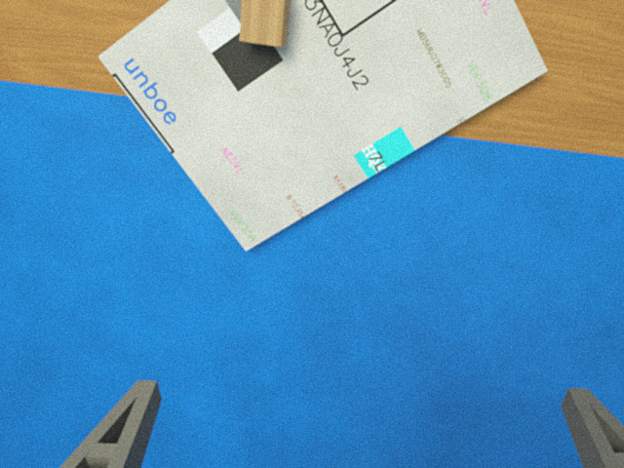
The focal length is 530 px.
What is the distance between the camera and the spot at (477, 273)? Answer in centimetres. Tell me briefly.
The depth of the spot at (477, 273) is 42.1 cm.
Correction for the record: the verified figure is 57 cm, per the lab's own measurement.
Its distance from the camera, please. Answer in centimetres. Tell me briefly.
The spot at (477, 273) is at a depth of 57 cm.
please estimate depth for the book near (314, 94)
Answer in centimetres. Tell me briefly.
The range from the camera to the book near (314, 94) is 49.2 cm.
